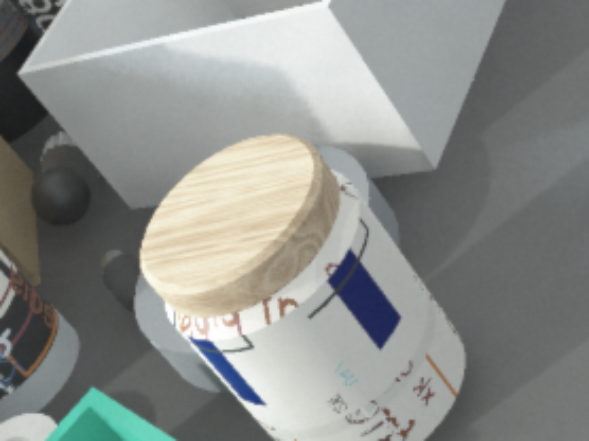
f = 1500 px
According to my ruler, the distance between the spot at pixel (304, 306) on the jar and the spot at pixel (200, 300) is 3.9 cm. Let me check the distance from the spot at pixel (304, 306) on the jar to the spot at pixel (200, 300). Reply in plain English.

Between the spot at pixel (304, 306) on the jar and the spot at pixel (200, 300), the distance is 3.9 cm.

